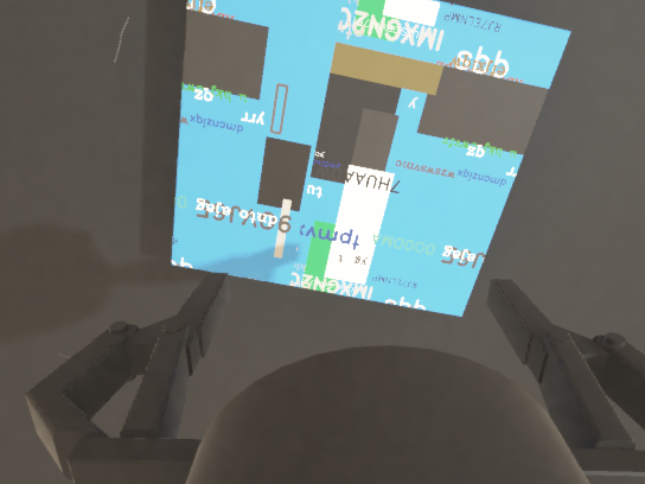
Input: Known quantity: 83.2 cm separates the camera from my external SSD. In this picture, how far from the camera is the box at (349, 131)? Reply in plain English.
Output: Somewhere near 22.6 cm.
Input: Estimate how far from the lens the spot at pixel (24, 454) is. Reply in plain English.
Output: Around 39.7 cm.
